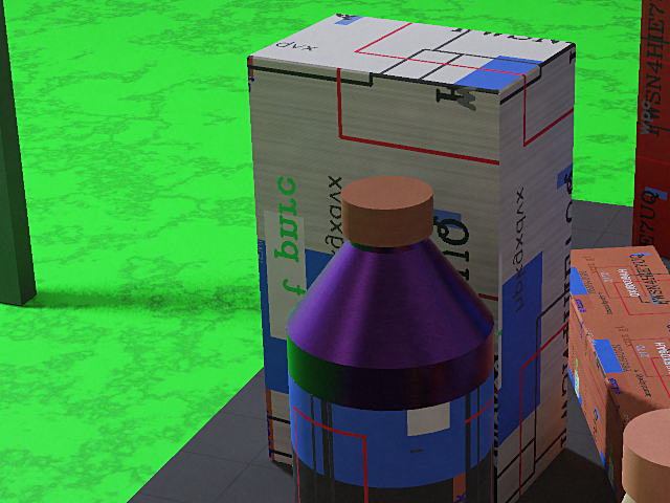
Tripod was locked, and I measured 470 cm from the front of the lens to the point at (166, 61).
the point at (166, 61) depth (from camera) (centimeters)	470
